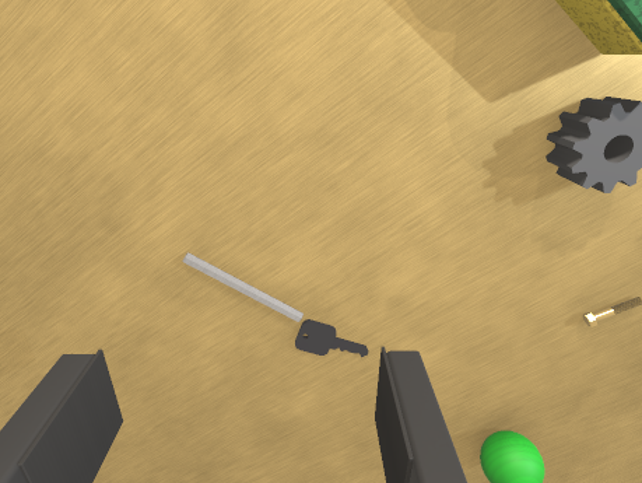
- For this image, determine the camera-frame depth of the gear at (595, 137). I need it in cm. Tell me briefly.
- About 17.5 cm.
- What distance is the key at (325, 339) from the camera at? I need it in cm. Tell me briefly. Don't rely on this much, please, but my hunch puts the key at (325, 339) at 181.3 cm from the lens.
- Somewhere near 24.7 cm.
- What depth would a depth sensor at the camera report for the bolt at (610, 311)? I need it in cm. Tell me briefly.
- Depth: 23.6 cm.
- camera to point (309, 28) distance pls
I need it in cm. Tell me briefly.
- It's roughly 17.6 cm from the lens.
